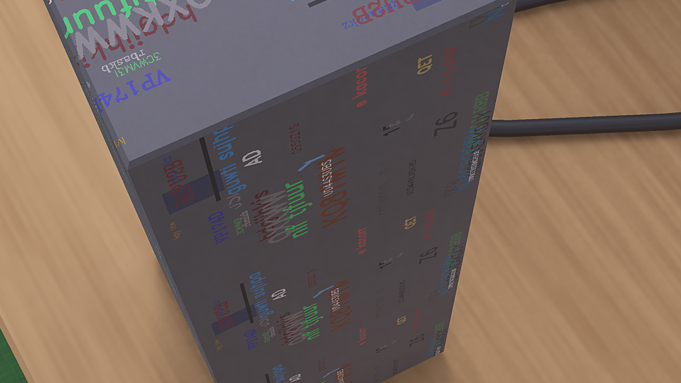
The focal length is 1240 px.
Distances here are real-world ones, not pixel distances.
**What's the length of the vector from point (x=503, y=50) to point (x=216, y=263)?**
6.6cm

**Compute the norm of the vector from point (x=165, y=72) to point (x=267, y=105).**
1.6cm

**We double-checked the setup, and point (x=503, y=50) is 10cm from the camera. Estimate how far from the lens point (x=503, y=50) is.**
10cm

